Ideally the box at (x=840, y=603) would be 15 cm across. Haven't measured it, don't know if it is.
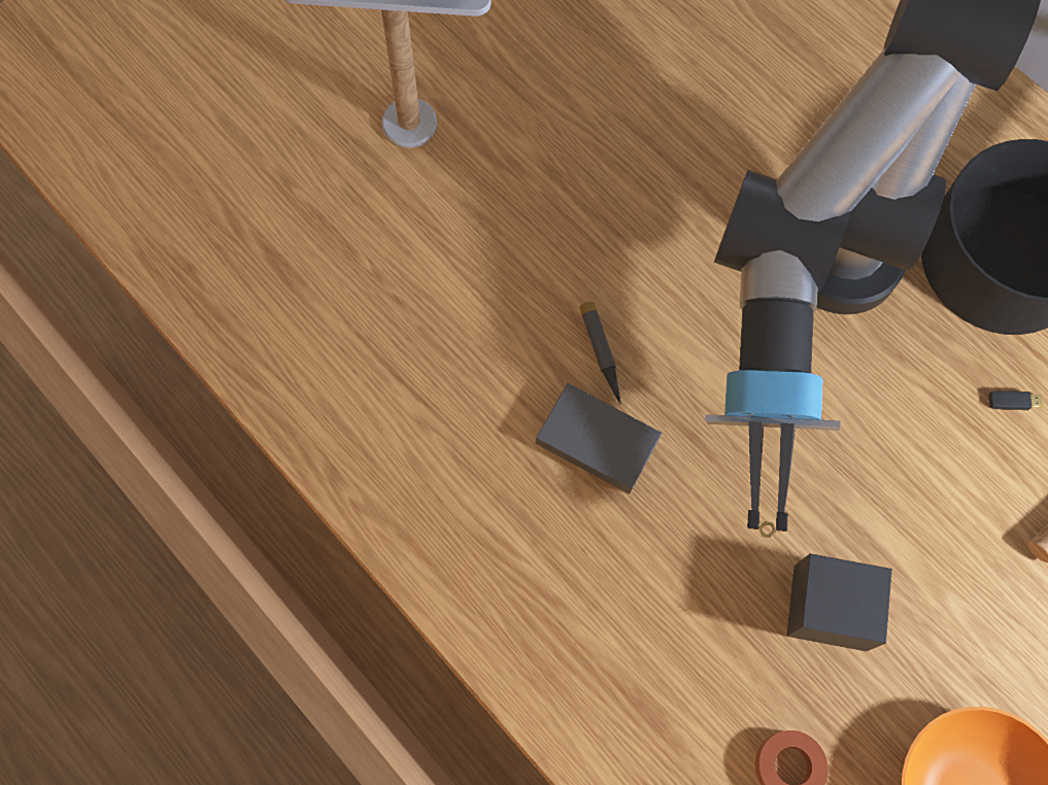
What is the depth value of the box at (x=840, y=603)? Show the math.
Actual size ≈ 8.2 cm
Endpoints: (792, 593), (888, 611)
Apparent size = √((888 - 792)² + (611 - 593)²) = 98 px
Focal length ≈ 1230 px
Distance = focal length × actual size / apparent size = 1230 × 8.2 / 98 = 102.9 cm
